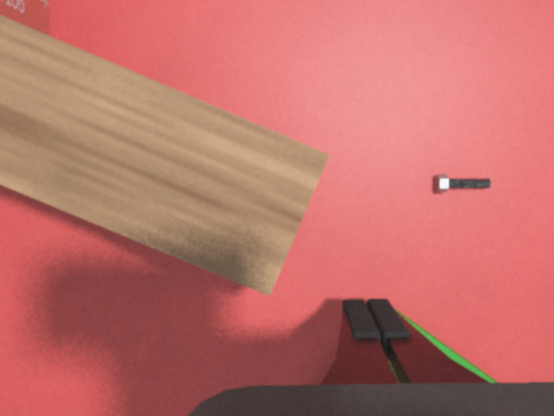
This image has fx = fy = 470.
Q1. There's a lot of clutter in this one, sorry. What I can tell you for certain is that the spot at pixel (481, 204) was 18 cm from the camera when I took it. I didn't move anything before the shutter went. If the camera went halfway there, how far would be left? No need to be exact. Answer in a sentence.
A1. That would be 9 cm.

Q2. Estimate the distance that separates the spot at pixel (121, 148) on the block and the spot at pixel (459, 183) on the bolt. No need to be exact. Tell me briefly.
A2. Straight line: 12 cm.

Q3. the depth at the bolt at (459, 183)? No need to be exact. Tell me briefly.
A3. Depth: 17 cm.

